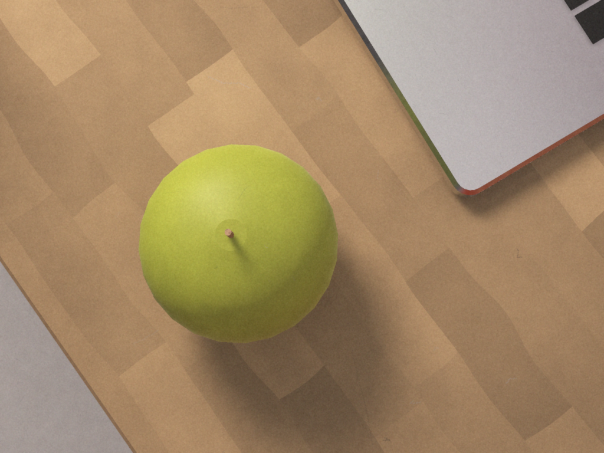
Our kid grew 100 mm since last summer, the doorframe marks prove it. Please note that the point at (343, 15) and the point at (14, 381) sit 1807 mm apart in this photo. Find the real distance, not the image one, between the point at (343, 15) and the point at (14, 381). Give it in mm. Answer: 1807
